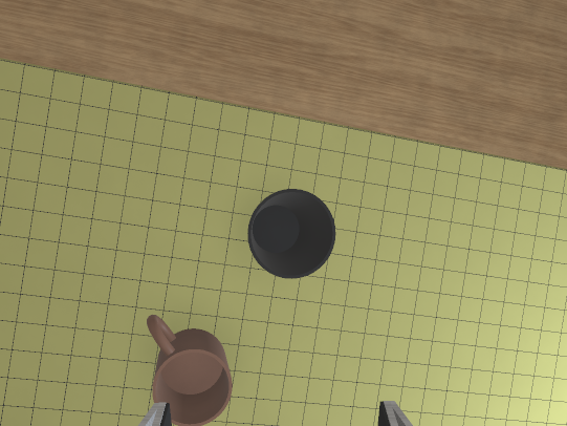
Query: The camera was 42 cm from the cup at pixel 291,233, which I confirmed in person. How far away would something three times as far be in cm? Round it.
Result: That comes to 126 cm.
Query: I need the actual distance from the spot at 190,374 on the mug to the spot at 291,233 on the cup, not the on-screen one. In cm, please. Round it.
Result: I get 14 cm.
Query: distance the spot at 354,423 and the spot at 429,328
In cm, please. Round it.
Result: 11 cm
